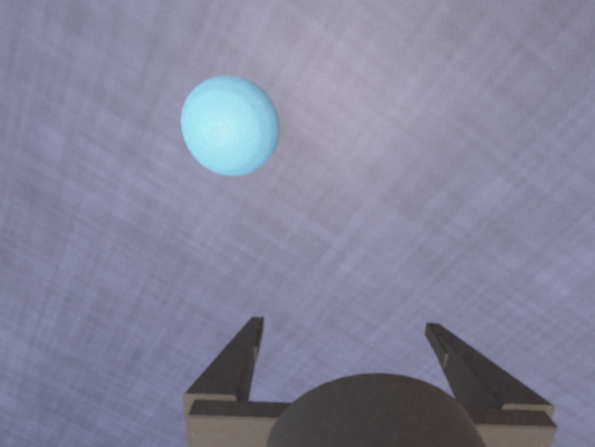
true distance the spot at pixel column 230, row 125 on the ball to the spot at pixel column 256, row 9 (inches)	2
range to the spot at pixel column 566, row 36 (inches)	5
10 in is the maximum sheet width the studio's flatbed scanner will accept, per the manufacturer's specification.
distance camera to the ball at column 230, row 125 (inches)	5
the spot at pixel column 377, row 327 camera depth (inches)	7
